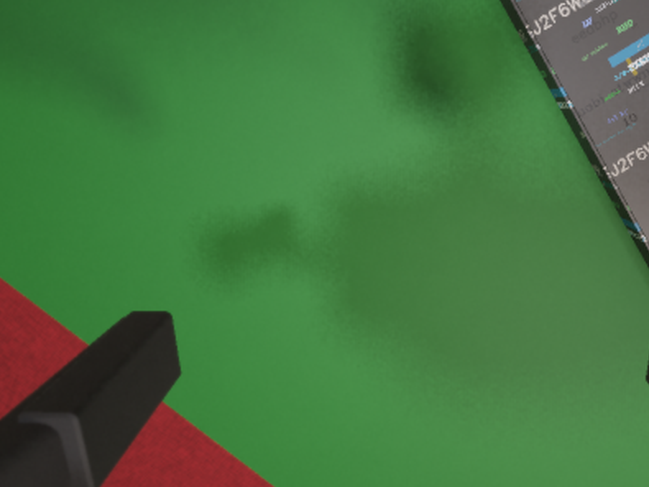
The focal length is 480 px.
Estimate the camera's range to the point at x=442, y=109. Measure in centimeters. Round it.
18 centimeters.

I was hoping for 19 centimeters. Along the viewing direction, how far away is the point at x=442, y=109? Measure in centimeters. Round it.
18 centimeters.

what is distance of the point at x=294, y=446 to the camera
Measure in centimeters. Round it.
23 centimeters.

